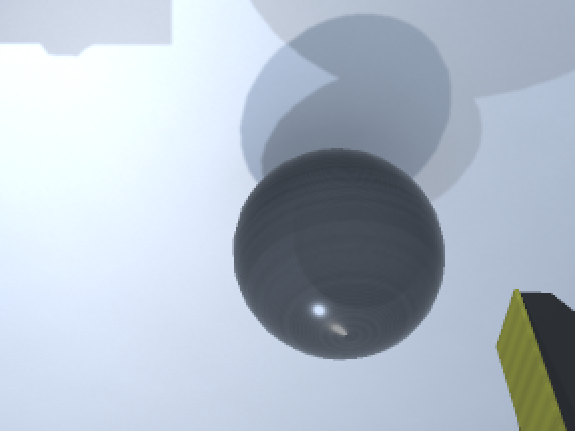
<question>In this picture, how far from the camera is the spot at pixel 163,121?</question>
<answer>17.1 cm</answer>
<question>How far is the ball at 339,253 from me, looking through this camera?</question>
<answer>15.3 cm</answer>
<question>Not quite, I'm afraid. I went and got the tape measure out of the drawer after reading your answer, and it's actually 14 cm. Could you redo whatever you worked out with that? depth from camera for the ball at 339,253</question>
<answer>14 cm</answer>
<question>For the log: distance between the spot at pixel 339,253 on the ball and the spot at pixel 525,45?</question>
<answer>4.3 cm</answer>
